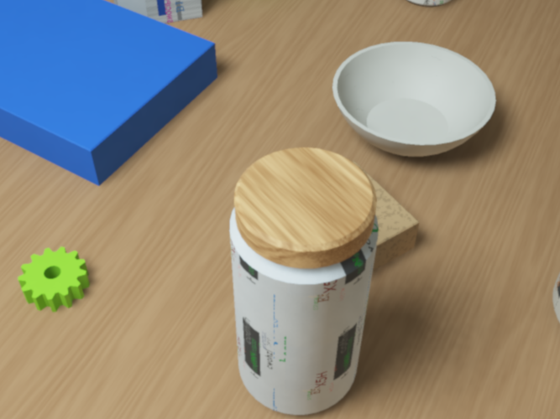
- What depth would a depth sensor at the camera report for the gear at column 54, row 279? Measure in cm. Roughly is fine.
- Approximately 45 centimetres.
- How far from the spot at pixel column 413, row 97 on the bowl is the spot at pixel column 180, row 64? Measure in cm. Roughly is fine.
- Approximately 17 centimetres.
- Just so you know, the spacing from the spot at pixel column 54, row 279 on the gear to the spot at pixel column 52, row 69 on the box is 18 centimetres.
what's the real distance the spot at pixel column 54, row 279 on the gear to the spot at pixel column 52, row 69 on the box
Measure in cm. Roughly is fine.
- 18 centimetres.
